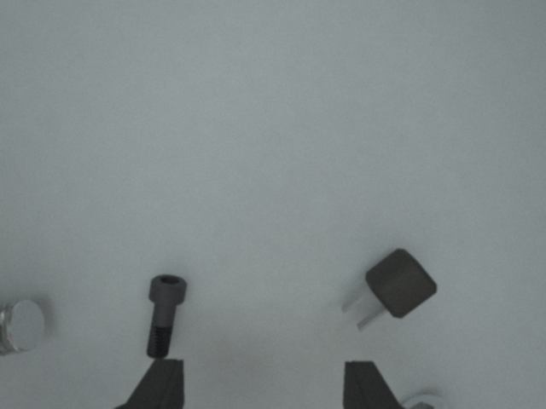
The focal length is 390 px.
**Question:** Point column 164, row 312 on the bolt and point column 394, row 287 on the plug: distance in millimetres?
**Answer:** 115

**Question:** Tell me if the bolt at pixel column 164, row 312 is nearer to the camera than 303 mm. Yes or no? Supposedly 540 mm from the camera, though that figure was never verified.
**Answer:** yes

